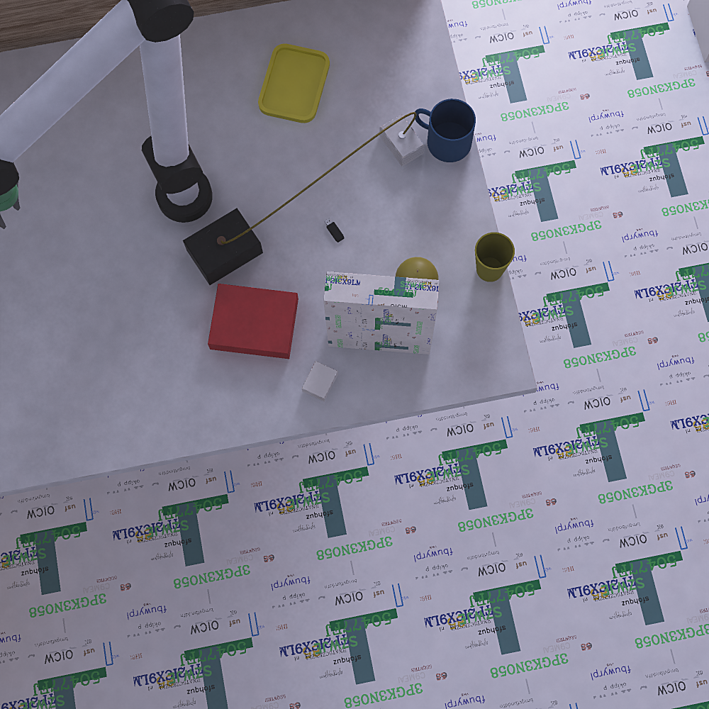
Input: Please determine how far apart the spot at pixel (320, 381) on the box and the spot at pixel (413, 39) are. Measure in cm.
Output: 77 centimeters
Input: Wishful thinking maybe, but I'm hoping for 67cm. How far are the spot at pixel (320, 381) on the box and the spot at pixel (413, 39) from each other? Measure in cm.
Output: 77 centimeters
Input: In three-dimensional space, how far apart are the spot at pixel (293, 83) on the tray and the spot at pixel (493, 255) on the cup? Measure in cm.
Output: 56 centimeters
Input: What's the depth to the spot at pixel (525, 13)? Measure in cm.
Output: 359 centimeters
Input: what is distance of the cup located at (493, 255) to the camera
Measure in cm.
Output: 242 centimeters
